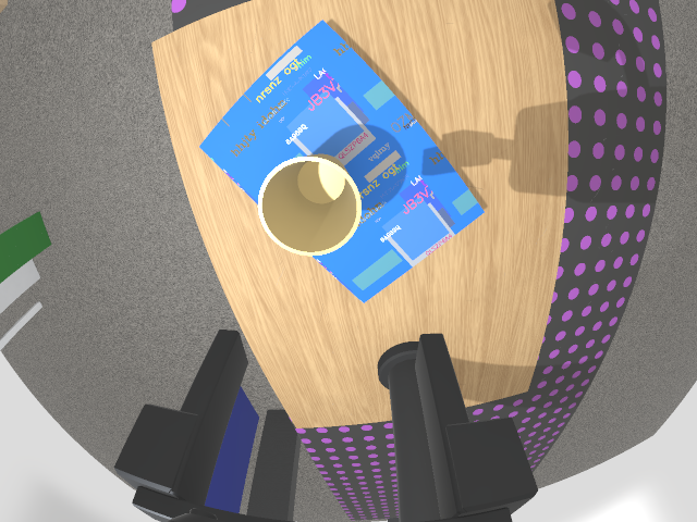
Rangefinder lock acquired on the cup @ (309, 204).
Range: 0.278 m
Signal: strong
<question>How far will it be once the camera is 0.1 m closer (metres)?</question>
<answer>0.178 m</answer>
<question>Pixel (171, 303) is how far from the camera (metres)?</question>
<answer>1.401 m</answer>
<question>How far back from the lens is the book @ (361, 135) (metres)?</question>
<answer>0.259 m</answer>
